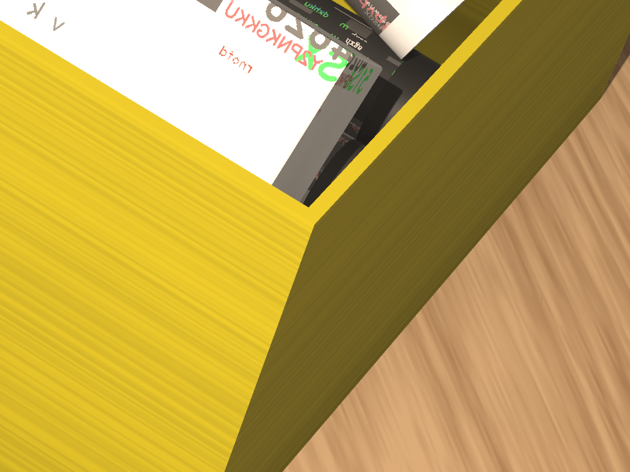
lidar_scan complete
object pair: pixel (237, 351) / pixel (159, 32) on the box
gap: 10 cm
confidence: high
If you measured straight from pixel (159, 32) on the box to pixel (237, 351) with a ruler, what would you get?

10 cm

